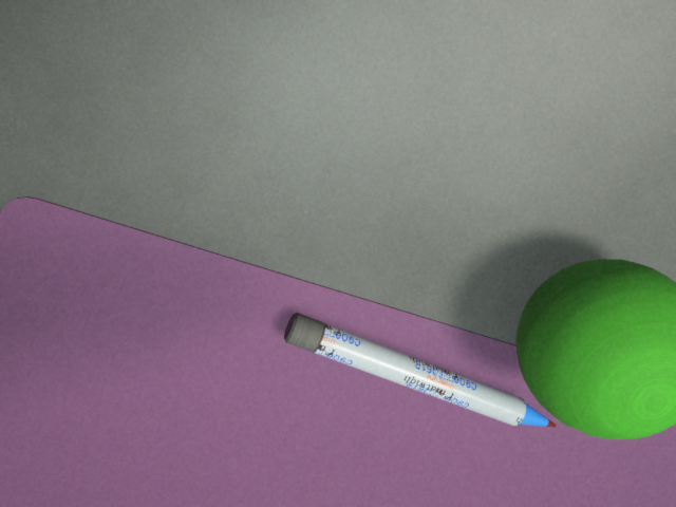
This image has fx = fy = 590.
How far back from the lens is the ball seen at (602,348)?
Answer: 19.5 cm
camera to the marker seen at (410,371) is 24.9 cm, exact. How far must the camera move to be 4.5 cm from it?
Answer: 20.4 cm
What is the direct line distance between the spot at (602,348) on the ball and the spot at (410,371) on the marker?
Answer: 8.1 cm
